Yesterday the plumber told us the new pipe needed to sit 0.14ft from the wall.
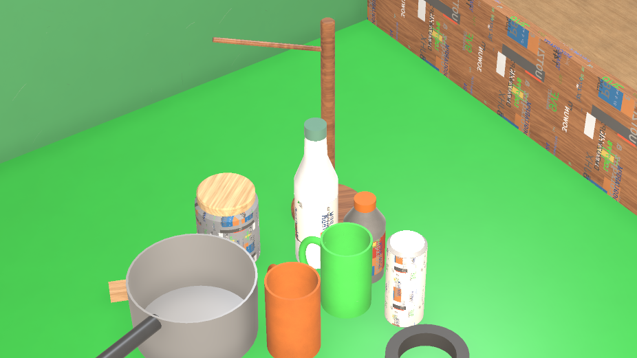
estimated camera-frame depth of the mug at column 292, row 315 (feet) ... 5.7
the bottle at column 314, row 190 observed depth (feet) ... 6.1
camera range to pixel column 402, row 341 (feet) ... 5.9
